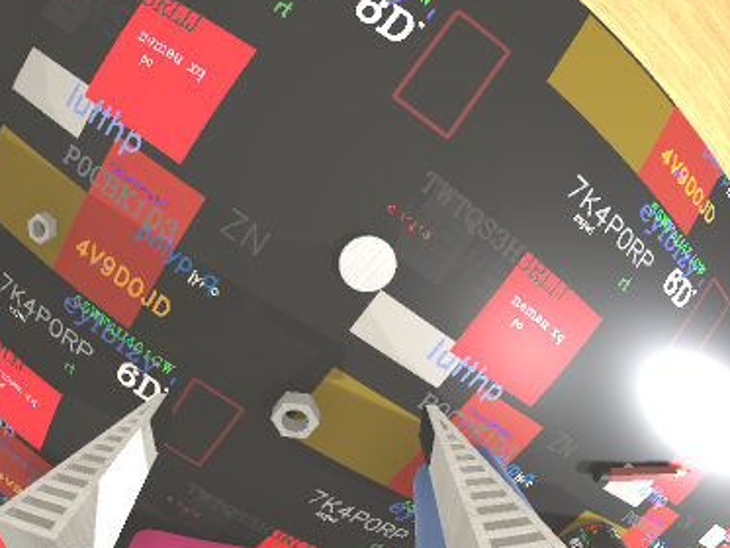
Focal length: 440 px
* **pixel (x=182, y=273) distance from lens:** 180 millimetres
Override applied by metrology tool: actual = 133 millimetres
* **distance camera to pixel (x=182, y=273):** 133 millimetres
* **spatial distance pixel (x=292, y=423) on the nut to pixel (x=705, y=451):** 219 millimetres
